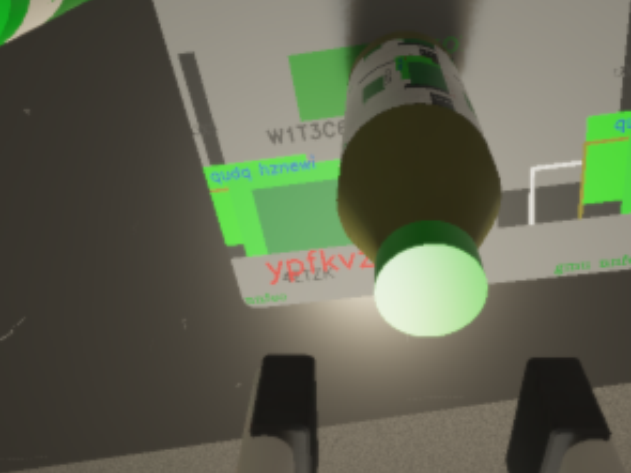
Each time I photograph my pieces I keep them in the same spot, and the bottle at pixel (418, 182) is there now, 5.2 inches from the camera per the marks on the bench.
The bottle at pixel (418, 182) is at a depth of 5.2 inches.
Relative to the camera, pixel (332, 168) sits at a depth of 9.7 inches.
